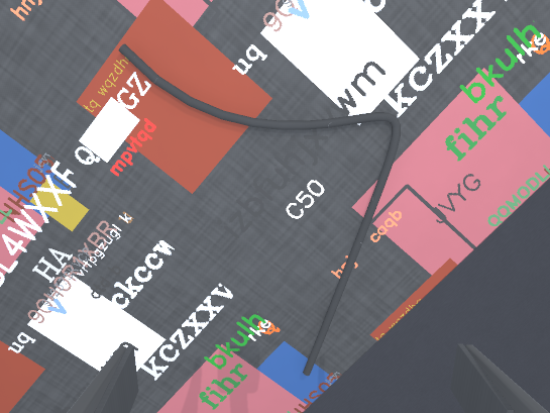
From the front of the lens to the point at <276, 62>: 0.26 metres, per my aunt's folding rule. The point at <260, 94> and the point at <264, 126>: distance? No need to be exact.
Around 0.02 metres
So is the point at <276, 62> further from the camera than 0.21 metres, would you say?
Yes
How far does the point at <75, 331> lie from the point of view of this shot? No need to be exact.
Around 0.31 metres
